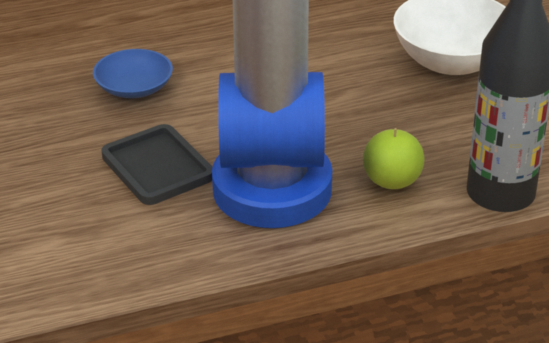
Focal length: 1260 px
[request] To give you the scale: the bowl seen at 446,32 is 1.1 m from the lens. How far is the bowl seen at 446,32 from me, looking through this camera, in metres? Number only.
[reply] 1.1
